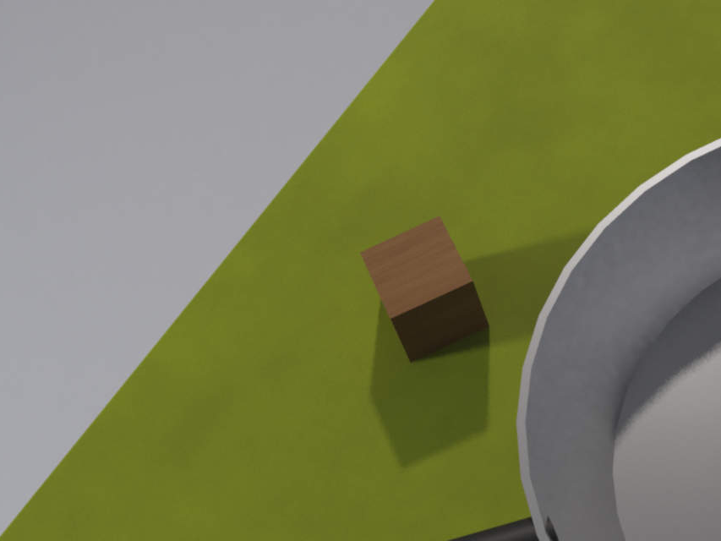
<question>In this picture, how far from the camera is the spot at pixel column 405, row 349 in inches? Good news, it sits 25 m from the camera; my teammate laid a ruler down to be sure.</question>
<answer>Roughly 25 in. The 25 m figure must have the wrong number or unit.</answer>
